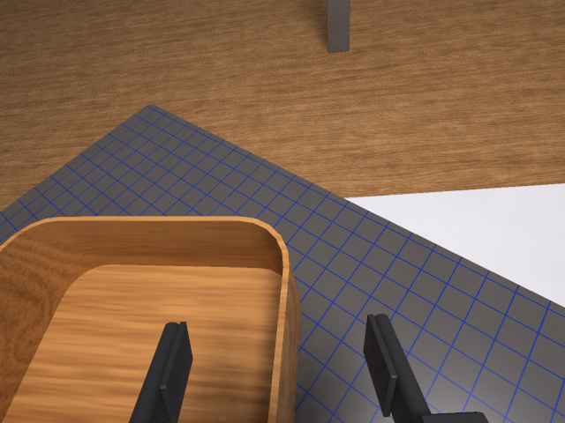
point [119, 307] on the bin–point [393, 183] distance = 38 inches.
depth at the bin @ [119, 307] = 12 inches.
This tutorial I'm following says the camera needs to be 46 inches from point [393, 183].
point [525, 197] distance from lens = 12 inches.
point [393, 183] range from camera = 43 inches.
